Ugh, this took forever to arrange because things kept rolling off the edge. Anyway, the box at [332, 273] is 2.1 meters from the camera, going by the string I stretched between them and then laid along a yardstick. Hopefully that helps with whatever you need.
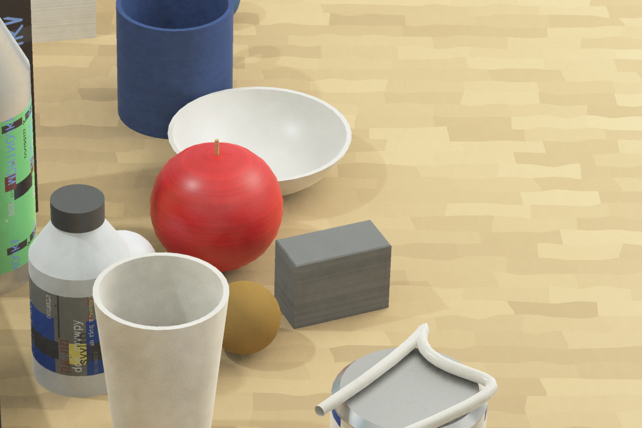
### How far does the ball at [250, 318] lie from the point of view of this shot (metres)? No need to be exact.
2

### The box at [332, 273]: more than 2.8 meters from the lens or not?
No.

